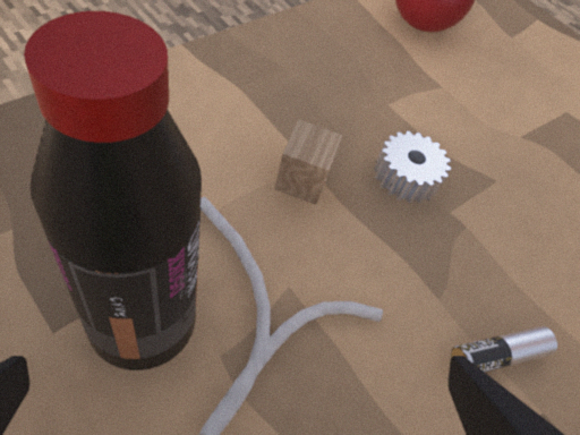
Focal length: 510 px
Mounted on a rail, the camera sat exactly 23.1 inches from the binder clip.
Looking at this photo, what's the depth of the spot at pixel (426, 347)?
9.7 inches
